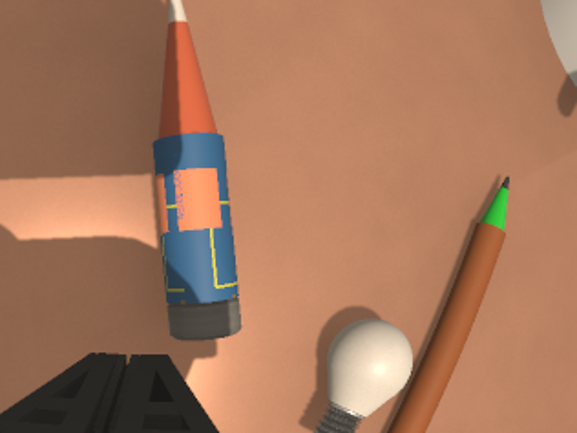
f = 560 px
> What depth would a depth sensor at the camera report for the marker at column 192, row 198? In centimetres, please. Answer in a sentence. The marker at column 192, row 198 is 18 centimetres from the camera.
The depth at the marker at column 192, row 198 is 18 cm.
